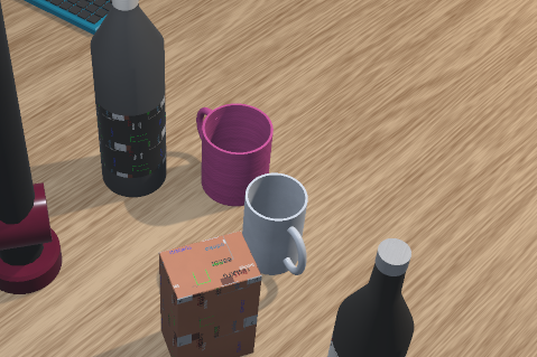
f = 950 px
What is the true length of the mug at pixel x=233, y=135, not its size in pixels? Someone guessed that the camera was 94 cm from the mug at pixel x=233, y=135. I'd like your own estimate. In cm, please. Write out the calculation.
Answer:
Depth: about 125.8 cm
Edge pixels: (233, 104), (241, 205)
Span in the image = sqrt((241 - 233)^2 + (205 - 104)^2) = 101 px
Actual span = depth * span in the image / focal length = 125.8 * 101 / 950 = 13.4 cm
